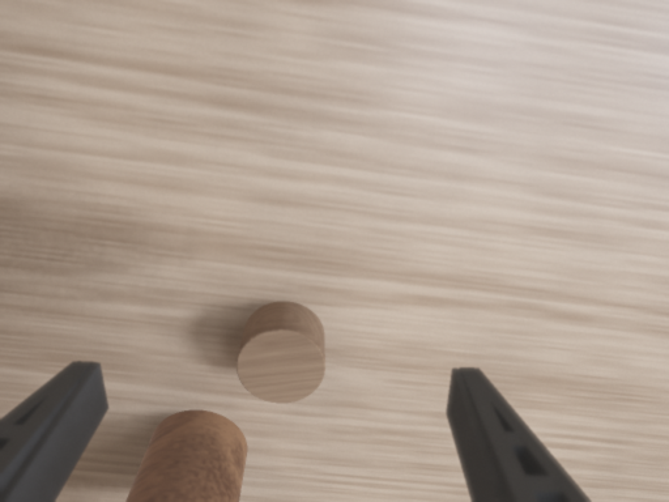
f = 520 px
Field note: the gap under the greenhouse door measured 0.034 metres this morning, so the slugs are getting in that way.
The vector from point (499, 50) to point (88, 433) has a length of 0.151 metres.
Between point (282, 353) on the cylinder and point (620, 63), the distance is 0.143 metres.
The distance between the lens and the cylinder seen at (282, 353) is 0.179 metres.
